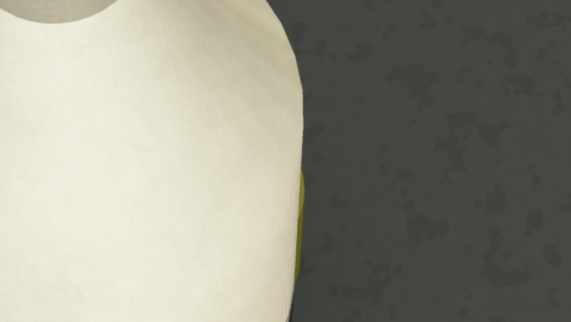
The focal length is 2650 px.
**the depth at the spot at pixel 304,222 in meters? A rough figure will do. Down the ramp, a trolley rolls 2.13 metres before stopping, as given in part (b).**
0.75 metres

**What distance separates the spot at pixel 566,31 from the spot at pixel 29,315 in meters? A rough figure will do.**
0.33 metres

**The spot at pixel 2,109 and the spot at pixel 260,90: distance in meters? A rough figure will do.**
0.05 metres

